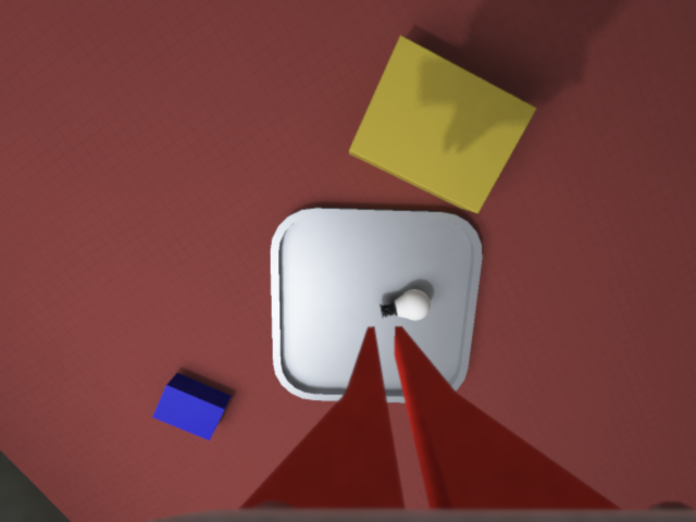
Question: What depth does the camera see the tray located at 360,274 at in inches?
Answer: Close to 12.2 in.

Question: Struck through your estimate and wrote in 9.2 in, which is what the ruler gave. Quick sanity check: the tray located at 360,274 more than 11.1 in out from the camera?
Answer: no

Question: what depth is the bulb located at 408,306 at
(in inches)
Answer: The camera is 8.7 in from the bulb located at 408,306.

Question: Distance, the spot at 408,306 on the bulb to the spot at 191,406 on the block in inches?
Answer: Straight line: 6.6 in.

